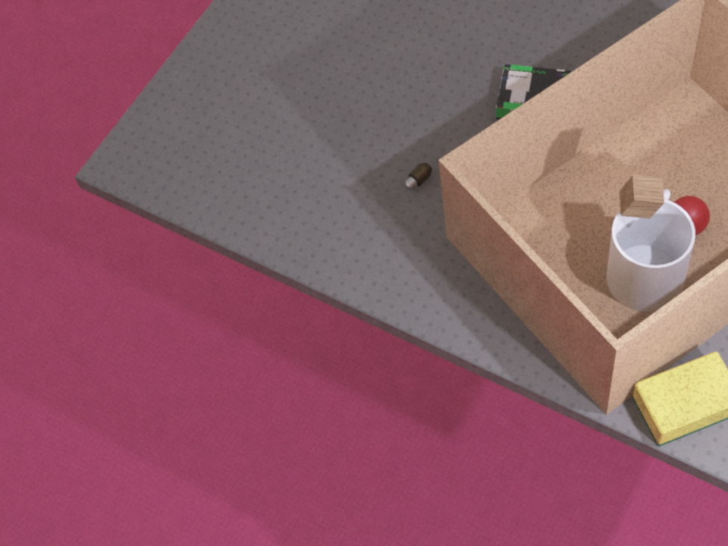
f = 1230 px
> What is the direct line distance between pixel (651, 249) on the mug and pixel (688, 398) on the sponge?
Somewhere around 0.7 feet.
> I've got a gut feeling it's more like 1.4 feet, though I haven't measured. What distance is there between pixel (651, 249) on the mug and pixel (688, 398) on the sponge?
About 0.7 feet.
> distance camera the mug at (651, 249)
The mug at (651, 249) sits about 4.8 feet away.
